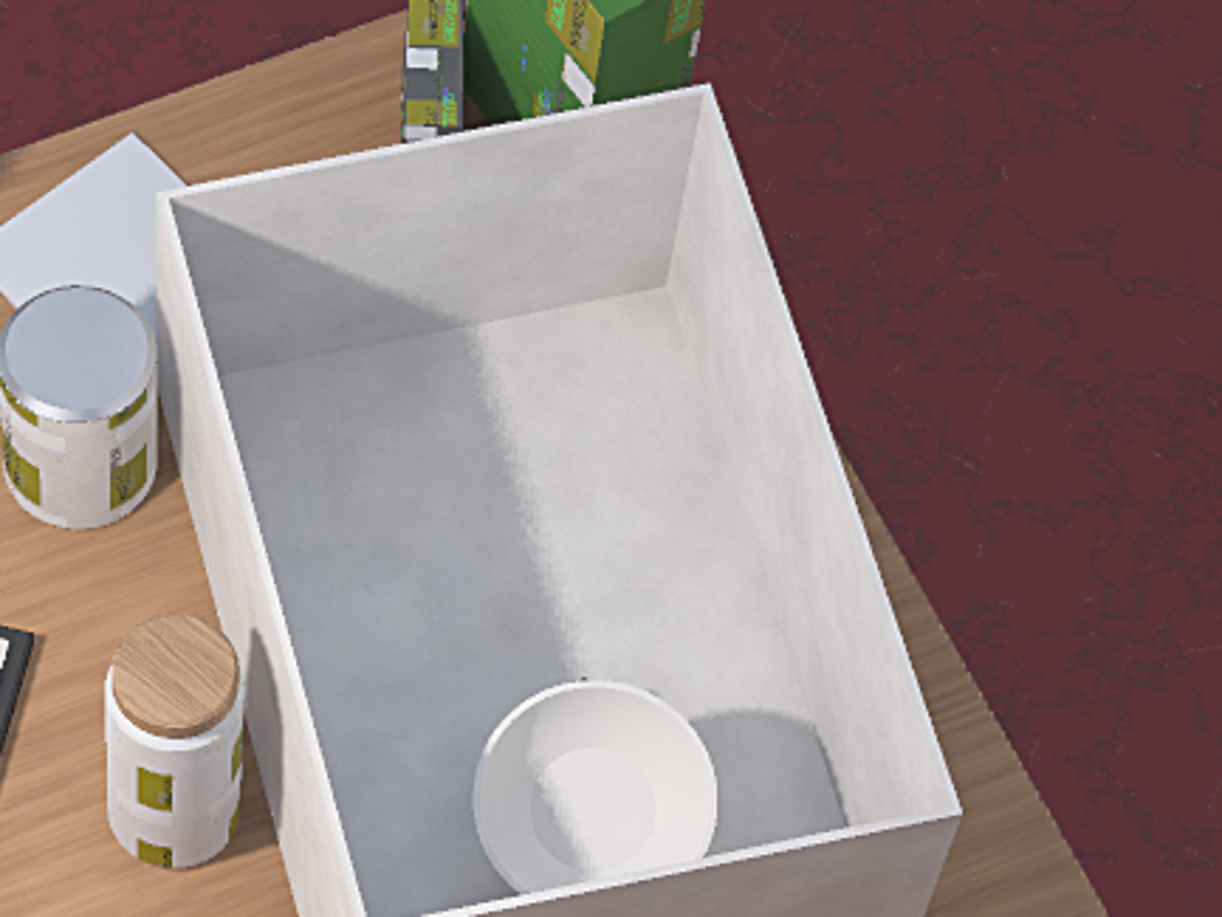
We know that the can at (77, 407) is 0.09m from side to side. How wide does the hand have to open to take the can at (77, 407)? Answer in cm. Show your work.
Real span: about 9.0 cm (your figure)
Answer: 9.0 cm
